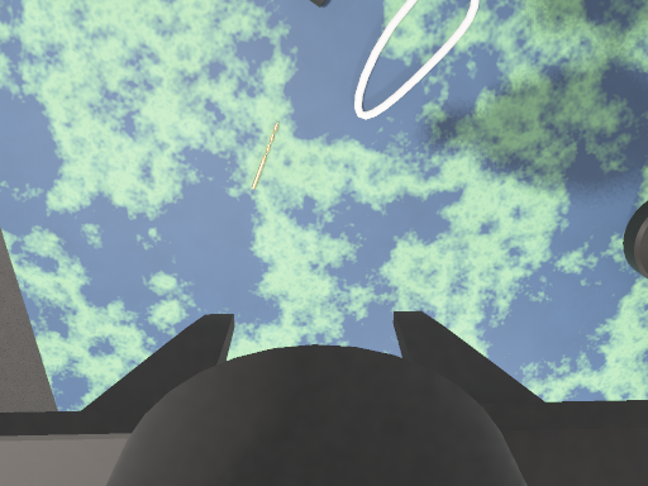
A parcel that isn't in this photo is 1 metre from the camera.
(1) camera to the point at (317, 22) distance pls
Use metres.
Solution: 0.387 m
